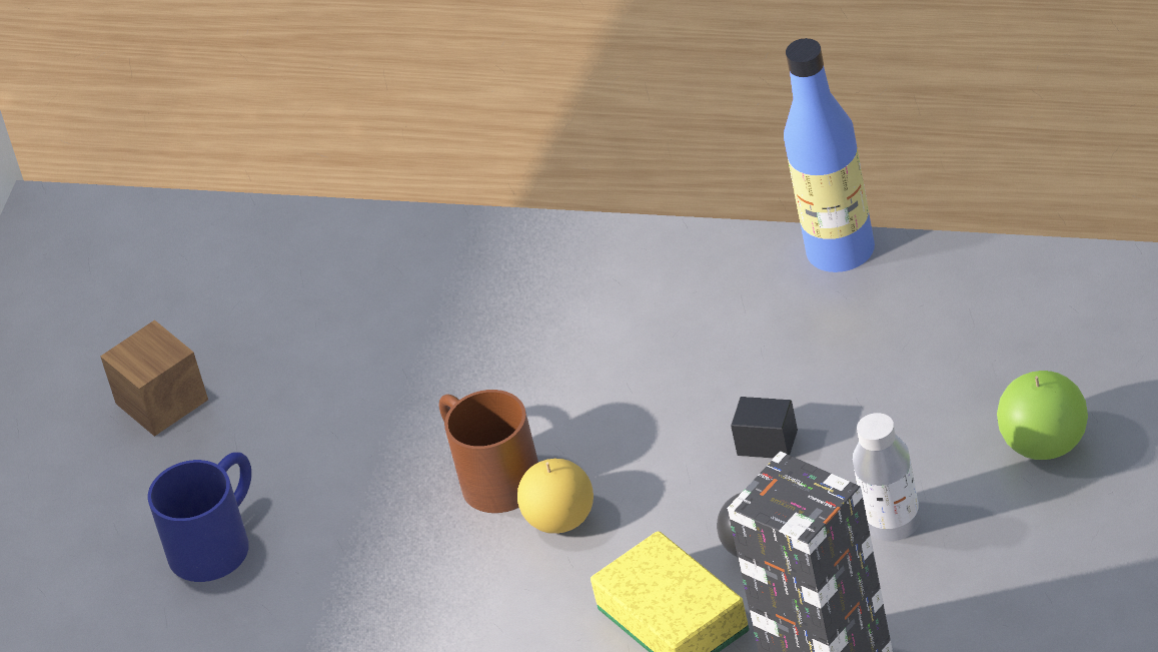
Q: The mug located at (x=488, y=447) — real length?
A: Around 0.3 feet long.
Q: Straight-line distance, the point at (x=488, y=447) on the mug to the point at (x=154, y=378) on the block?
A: Close to 1.1 feet.
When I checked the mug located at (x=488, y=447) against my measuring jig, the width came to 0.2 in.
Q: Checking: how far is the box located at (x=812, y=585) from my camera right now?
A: I'd say 13.8 feet.
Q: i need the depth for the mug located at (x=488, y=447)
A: 14.8 feet from the camera.
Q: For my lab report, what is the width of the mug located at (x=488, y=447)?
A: About 0.2 feet, going by the photo. Is 0.2 in a typo?
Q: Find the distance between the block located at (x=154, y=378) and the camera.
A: It's about 15.3 feet away.
